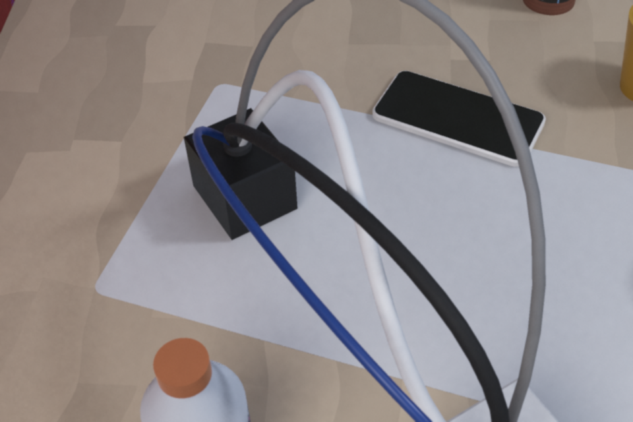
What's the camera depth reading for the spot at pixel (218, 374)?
0.495 m from the camera.

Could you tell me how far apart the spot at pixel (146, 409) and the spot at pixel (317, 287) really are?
Around 0.225 m, point to point.

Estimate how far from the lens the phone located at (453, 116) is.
The depth is 0.803 m.

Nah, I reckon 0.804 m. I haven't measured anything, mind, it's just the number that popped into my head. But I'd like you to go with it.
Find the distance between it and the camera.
Around 0.803 m.

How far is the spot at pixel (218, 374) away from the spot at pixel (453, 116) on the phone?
I'd say 0.398 m.

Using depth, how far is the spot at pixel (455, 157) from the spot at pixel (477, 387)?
roughly 0.229 m

